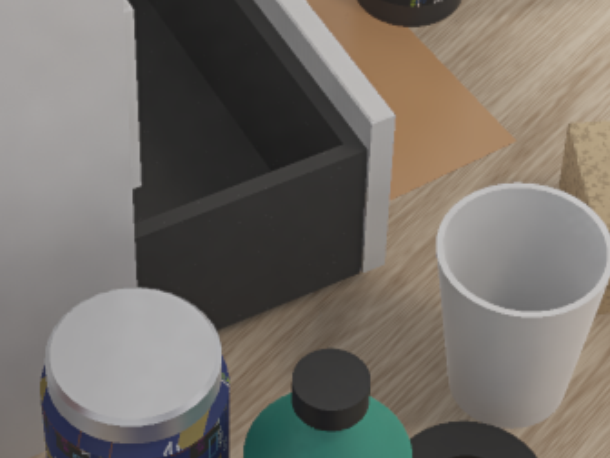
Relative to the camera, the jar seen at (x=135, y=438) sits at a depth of 900 millimetres.
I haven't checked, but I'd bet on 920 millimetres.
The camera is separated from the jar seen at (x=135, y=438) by 900 millimetres.
